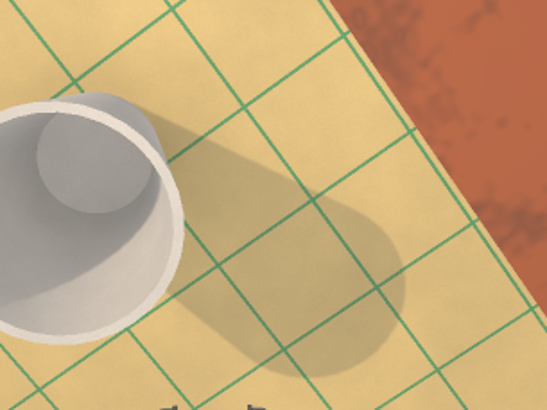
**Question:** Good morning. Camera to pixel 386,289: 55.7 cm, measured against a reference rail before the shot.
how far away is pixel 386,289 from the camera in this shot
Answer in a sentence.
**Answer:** The distance between the lens and pixel 386,289 is 55.7 cm.

